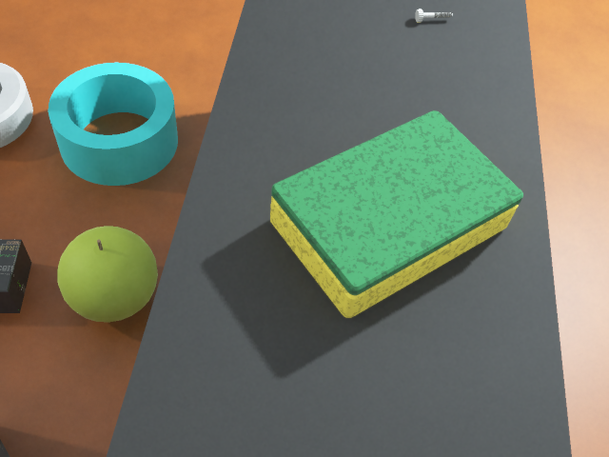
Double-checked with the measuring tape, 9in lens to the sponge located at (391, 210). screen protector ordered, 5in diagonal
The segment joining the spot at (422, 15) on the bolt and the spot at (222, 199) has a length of 6in.
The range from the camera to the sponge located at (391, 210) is 9in.
